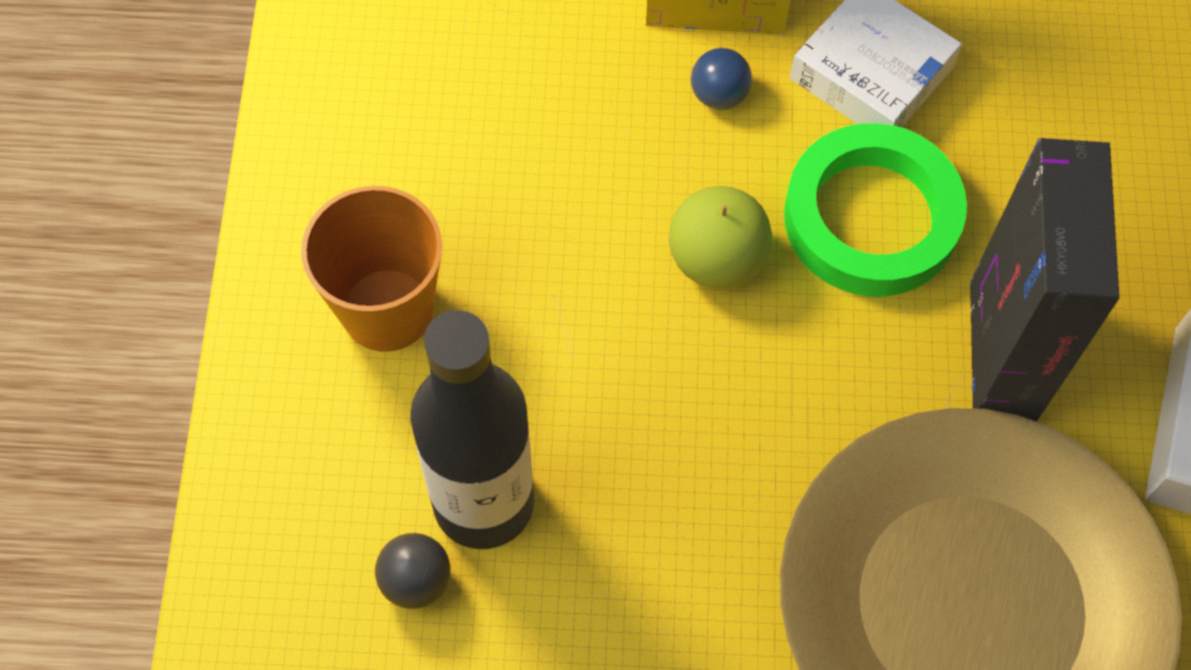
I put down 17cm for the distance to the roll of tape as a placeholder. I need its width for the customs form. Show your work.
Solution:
Distance ~ 104.8 cm
Edges: (788, 185), (960, 234)
Size in pixels = sqrt((960 - 788)**2 + (234 - 185)**2) = 179 px
Focal length ~ 1690 px
Physical size = distance * size in pixels / focal length = 104.8 * 179 / 1690 = 11.1 cm
